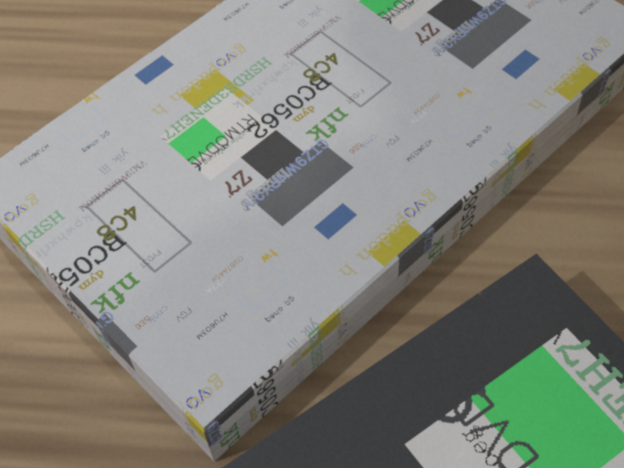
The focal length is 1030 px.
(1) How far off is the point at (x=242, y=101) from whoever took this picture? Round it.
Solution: 30 centimeters
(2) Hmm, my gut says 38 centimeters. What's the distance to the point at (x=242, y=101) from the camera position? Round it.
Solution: 30 centimeters
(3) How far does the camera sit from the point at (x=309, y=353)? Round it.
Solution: 27 centimeters
